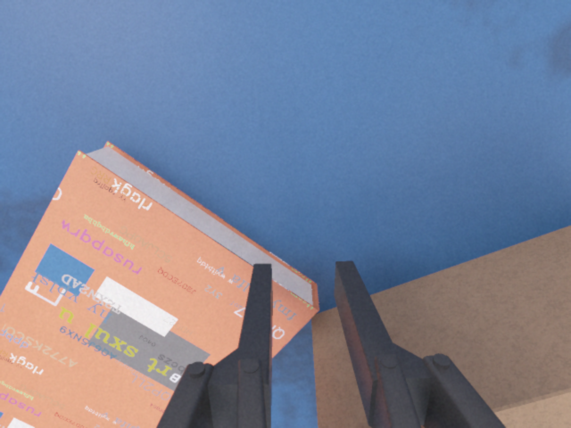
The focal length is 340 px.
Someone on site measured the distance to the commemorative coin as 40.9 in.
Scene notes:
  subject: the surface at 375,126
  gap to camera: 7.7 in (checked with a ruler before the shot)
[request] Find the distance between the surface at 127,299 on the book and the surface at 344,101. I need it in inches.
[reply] 6.8
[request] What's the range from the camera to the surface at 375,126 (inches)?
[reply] 7.7
